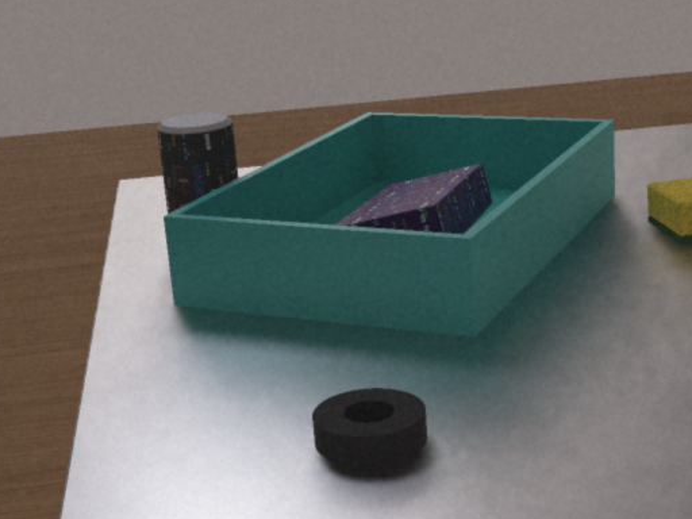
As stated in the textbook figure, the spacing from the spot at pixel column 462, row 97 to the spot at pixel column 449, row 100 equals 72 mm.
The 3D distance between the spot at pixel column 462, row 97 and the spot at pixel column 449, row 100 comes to 72 mm.
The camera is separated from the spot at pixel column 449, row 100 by 5759 mm.
